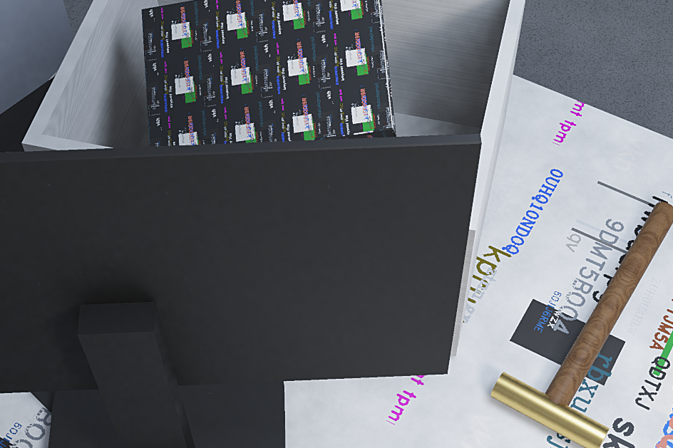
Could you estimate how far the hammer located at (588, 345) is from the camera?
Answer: 112 centimetres
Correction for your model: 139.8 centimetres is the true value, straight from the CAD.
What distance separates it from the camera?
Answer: 139.8 centimetres
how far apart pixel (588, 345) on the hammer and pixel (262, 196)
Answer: 60.6 centimetres
